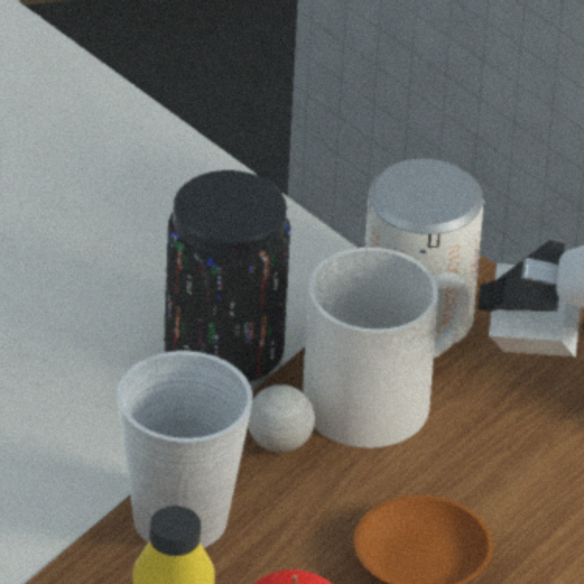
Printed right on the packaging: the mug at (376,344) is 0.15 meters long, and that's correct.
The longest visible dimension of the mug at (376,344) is 0.15 meters.
